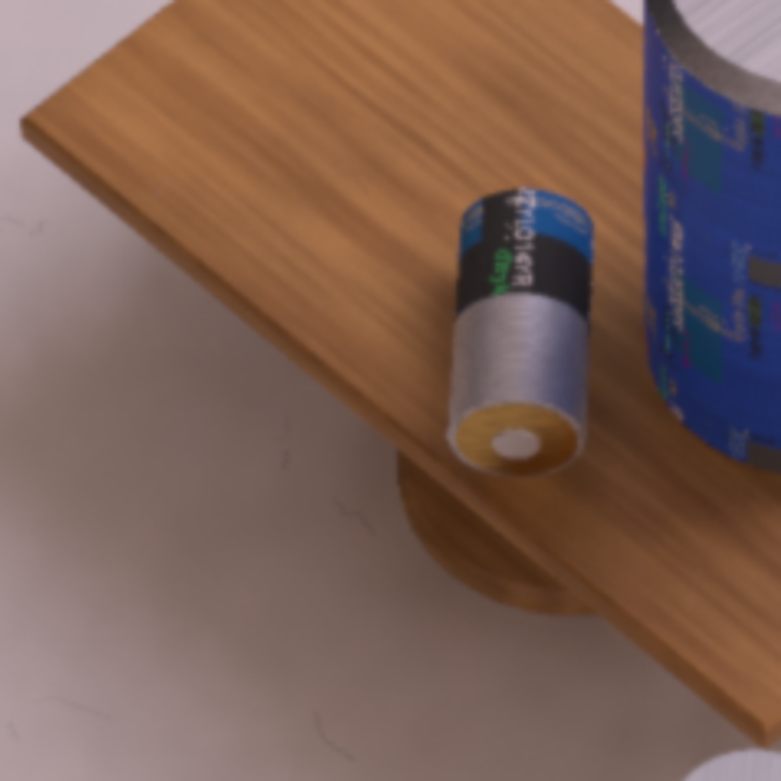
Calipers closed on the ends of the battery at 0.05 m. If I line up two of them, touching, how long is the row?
0.1 m
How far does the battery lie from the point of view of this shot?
1.56 m
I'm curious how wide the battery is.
0.02 m
